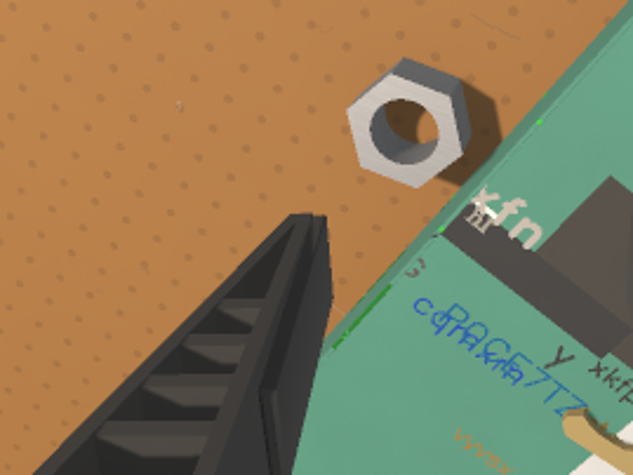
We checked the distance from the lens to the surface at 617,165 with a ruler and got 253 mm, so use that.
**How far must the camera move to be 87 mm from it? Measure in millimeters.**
166

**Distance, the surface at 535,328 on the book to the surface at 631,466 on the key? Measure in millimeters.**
59

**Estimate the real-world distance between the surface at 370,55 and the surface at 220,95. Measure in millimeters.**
57

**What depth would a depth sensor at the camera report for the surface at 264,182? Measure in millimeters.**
326

